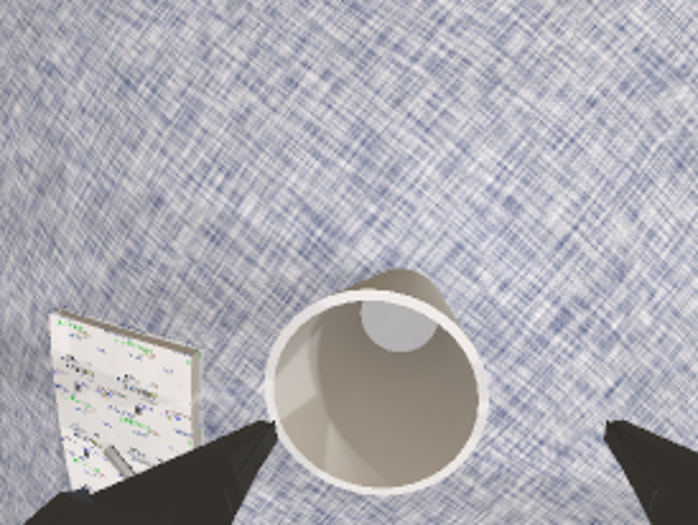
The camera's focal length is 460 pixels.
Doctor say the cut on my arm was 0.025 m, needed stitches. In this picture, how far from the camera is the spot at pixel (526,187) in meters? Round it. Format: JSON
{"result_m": 0.22}
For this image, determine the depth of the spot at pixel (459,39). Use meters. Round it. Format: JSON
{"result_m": 0.21}
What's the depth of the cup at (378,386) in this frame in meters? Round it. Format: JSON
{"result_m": 0.2}
